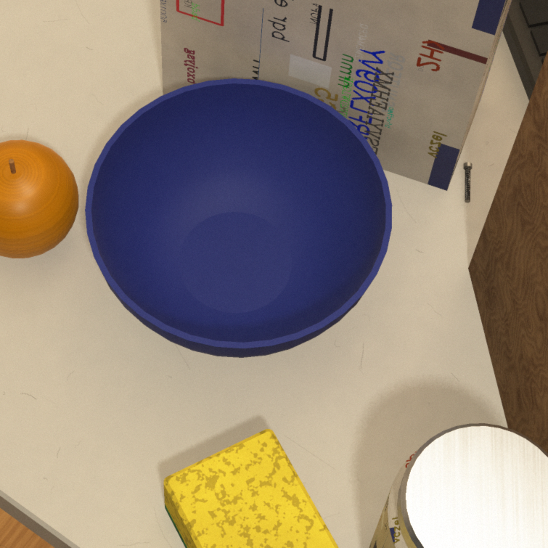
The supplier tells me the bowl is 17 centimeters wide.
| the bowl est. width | 17 centimeters. |
